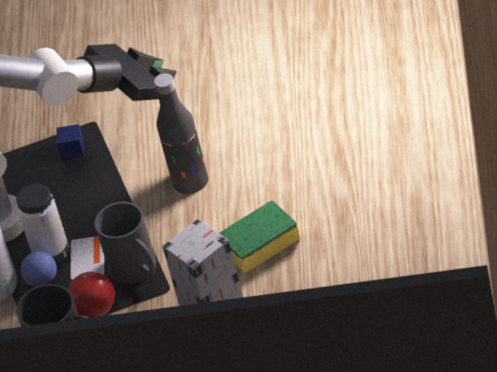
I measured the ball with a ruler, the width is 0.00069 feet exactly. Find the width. It looks closer to 0.2 feet, so I'd double-check that 0.00069 feet.
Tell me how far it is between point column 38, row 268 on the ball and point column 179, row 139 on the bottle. 1 foot.
